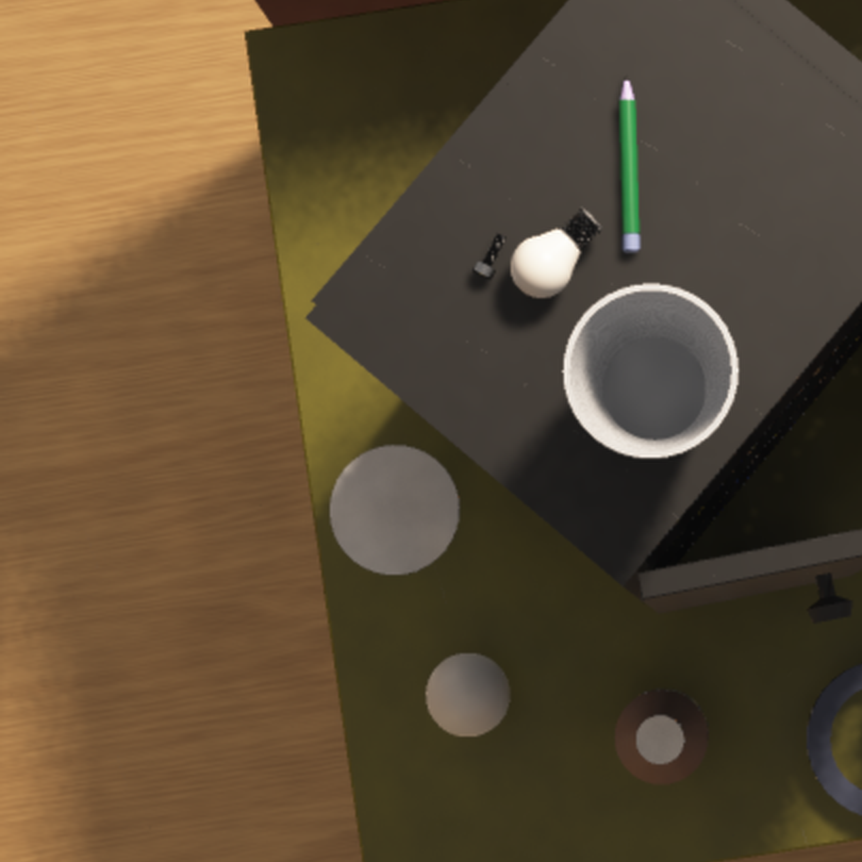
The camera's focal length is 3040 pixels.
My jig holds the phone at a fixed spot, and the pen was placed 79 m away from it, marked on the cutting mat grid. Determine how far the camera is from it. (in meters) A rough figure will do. 79 m can't be right. It looks like about 1.6 m.
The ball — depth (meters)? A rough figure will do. Roughly 2 m.
